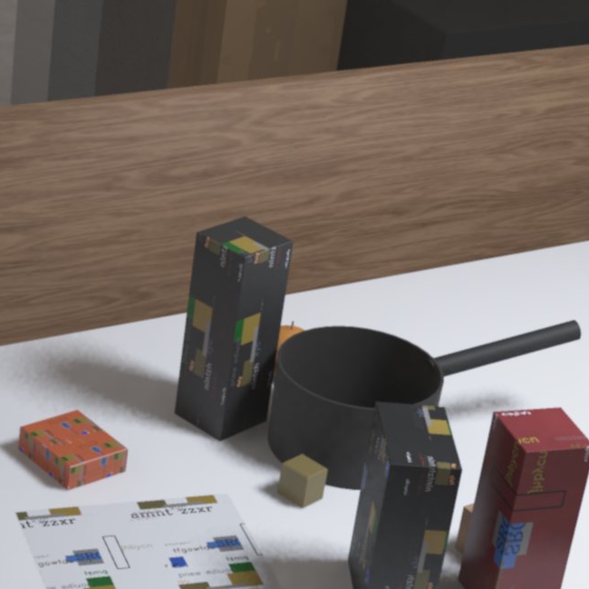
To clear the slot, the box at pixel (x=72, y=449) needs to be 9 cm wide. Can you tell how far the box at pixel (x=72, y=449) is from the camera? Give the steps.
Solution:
Actual size: about 9.1 cm
Endpoints: (37, 421), (107, 477)
Size in the image = sqrt((107 - 37)^2 + (477 - 421)^2) = 90 px
Focal length: about 1960 px
Distance from the camera = focal length * actual size / size in the image = 1960 * 9.1 / 90 = 198.2 cm
